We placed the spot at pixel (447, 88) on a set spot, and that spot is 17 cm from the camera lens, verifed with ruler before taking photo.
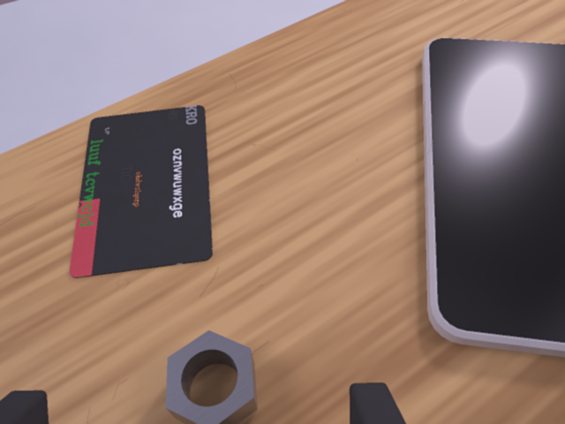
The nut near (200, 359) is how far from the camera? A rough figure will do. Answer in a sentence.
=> The camera depth at the nut near (200, 359) is 12 cm.
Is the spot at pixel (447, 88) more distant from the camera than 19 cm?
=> No
